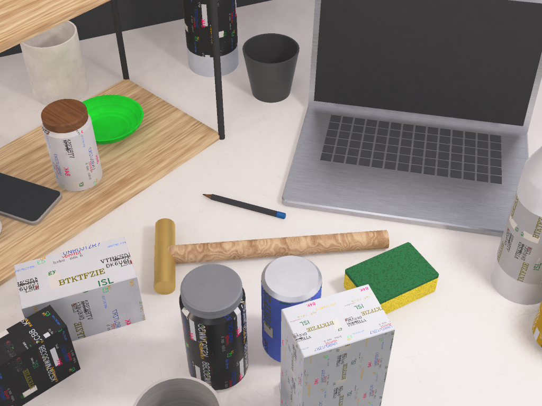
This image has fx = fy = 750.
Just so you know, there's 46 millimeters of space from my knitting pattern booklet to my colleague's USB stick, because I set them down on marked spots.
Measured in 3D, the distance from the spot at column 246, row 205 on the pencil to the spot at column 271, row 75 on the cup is 249 millimeters.
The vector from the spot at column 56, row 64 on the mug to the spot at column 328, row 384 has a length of 719 millimeters.
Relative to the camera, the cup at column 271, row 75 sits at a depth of 1185 millimeters.
